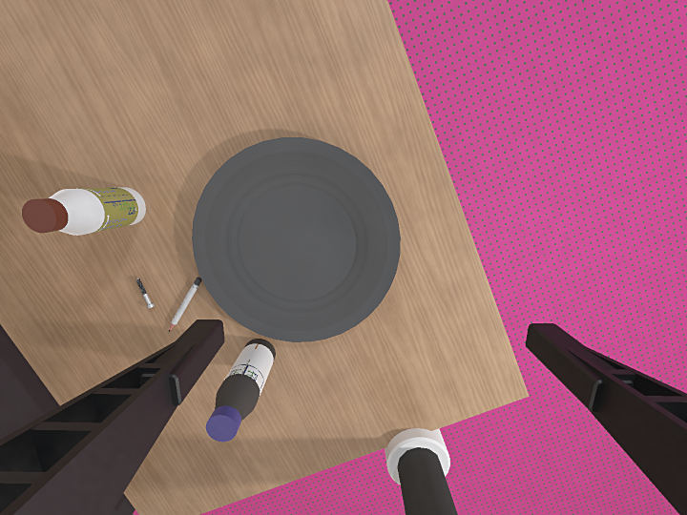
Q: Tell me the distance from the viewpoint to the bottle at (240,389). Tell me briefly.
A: The scene depth at the bottle at (240,389) is 34.1 cm.
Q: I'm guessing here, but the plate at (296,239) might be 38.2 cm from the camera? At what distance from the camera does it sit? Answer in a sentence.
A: The range from the camera to the plate at (296,239) is 40.7 cm.
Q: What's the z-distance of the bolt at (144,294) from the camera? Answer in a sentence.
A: The camera sees the bolt at (144,294) at a depth of 42.2 cm.
